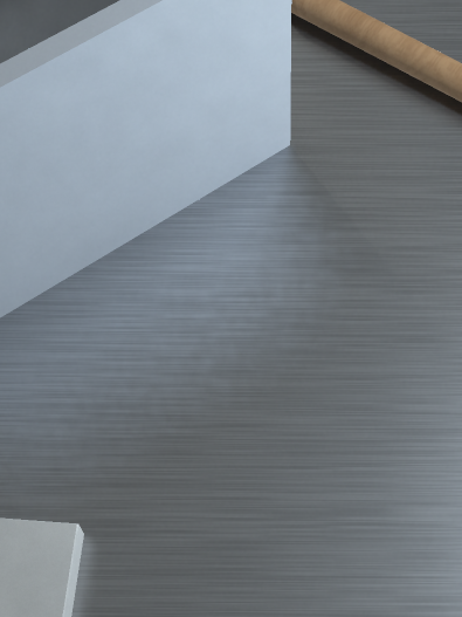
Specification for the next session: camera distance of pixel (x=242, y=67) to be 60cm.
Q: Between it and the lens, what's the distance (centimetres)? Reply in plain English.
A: Along the camera's viewing axis, pixel (x=242, y=67) is 74.4cm out.
